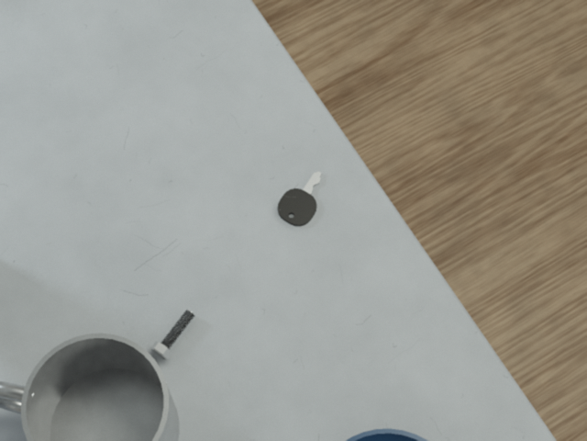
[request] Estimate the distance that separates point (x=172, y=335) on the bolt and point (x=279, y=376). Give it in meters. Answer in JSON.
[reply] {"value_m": 0.076}
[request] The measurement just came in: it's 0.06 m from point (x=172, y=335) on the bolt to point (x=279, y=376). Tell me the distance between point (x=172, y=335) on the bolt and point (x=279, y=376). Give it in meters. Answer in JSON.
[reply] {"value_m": 0.06}
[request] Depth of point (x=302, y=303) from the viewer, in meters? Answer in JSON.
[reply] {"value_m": 0.604}
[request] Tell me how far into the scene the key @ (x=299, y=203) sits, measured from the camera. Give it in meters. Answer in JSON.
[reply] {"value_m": 0.622}
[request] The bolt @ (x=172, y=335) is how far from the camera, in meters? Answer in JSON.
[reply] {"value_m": 0.589}
